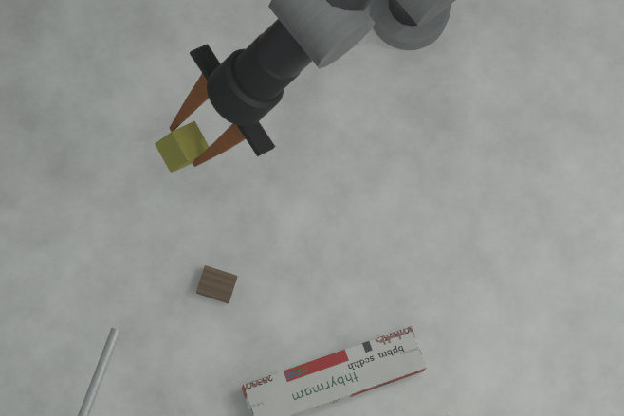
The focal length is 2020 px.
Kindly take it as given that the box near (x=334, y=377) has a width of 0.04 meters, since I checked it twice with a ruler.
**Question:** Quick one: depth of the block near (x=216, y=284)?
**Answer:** ~1.77 meters

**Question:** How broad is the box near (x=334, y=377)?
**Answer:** 0.04 meters

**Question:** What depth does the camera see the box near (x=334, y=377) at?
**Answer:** ~1.74 meters

